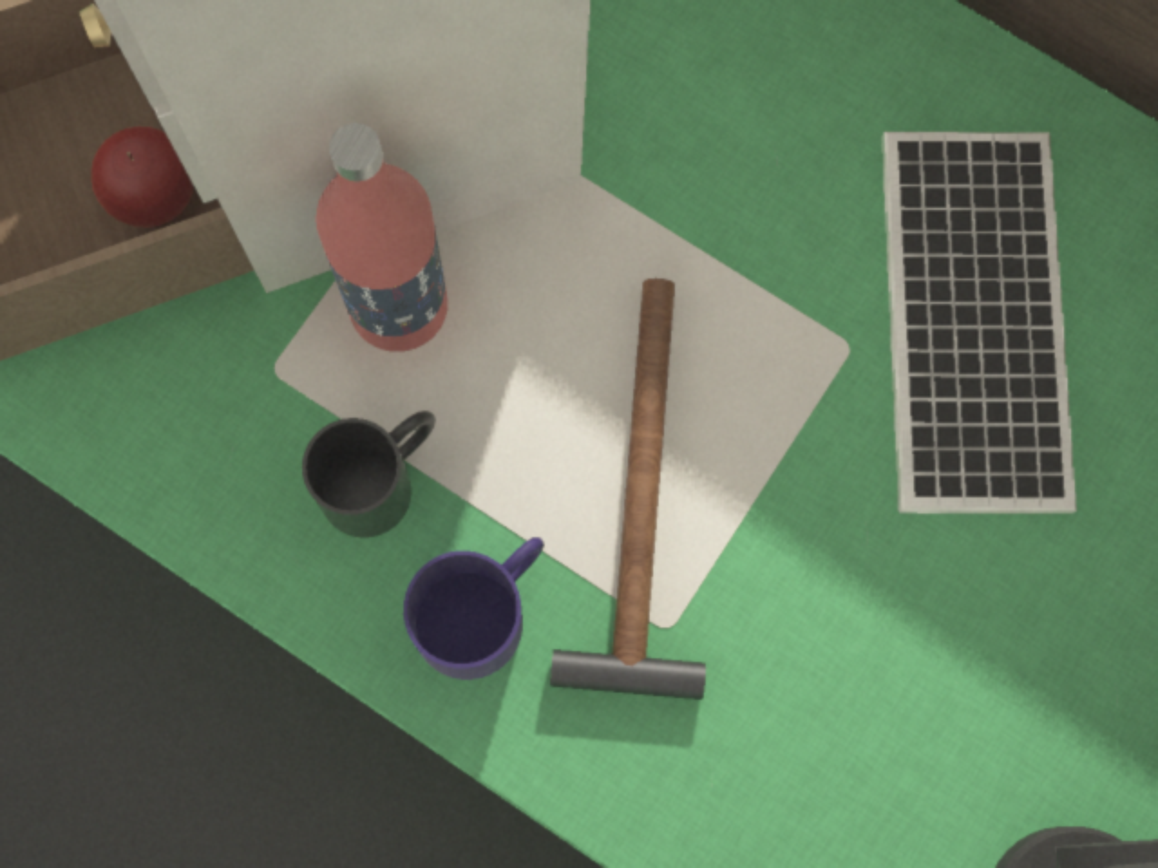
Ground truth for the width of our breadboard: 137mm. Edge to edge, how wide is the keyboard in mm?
Probably around 130mm.
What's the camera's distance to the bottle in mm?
It's roughly 1070mm from the lens.
